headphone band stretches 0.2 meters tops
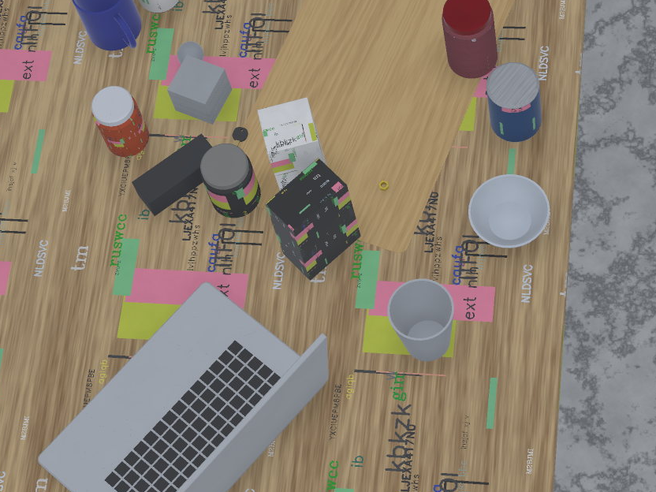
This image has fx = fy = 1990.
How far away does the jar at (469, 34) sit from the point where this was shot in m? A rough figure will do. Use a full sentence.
The scene depth at the jar at (469, 34) is 2.8 meters.
